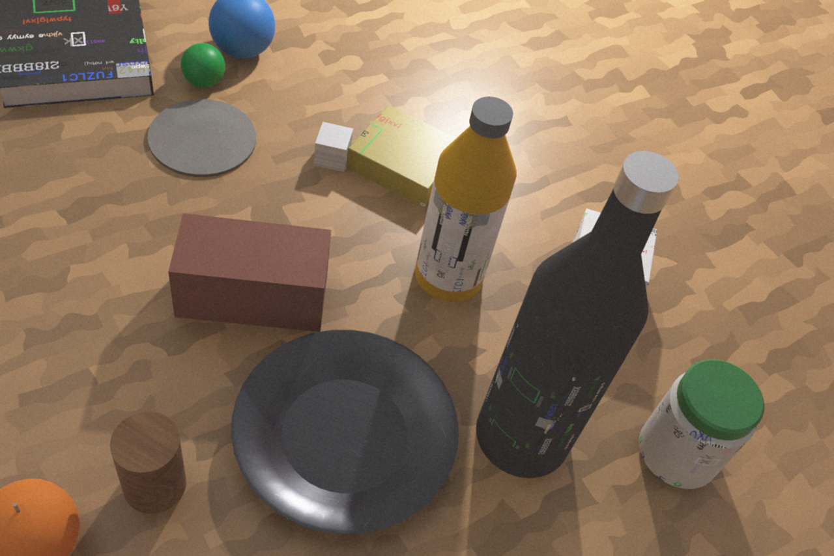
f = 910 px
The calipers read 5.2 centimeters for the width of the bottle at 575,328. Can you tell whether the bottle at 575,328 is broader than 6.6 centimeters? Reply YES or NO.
NO
